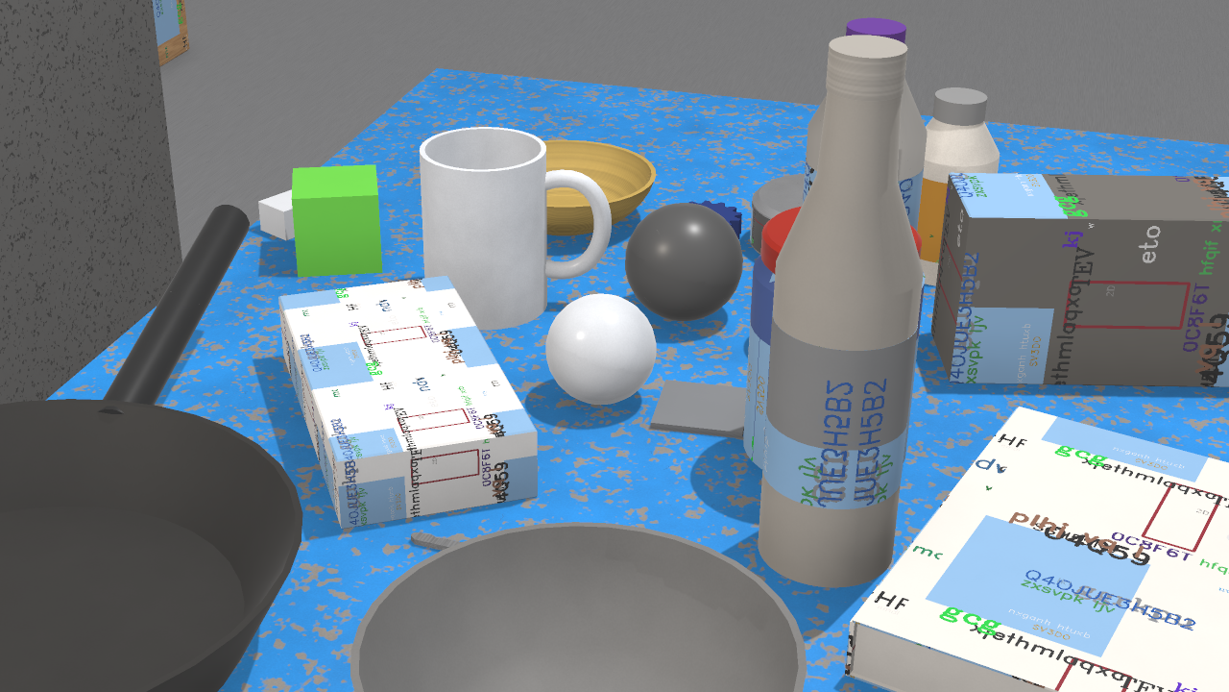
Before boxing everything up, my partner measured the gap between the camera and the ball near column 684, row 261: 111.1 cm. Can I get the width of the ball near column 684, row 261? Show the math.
Distance from the camera ≈ 111.1 cm (as stated)
Edges: (625, 261), (742, 261)
Span in the image = 742 - 625 = 117 px
Focal length ≈ 1650 px
True span = distance from the camera * span in the image / focal length = 111.1 * 117 / 1650 = 7.9 cm
